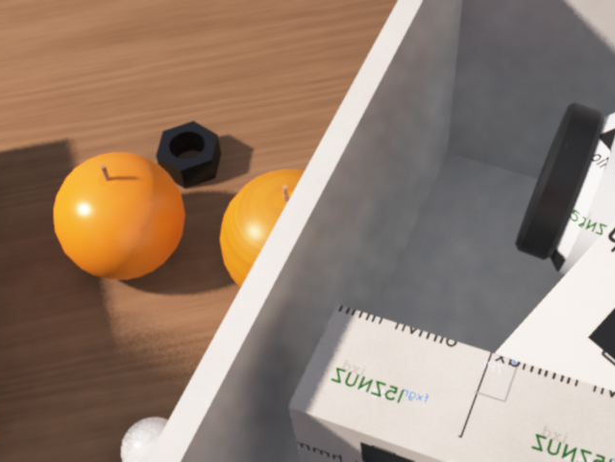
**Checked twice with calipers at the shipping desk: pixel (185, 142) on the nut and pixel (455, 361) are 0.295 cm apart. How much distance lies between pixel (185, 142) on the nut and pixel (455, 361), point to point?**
About 0.295 meters, going by the photo. Is 0.295 cm a typo?

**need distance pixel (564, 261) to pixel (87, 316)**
I'd say 0.256 meters.

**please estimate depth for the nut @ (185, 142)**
That's 0.578 meters.

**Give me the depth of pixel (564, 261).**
Roughly 0.388 meters from the viewpoint.

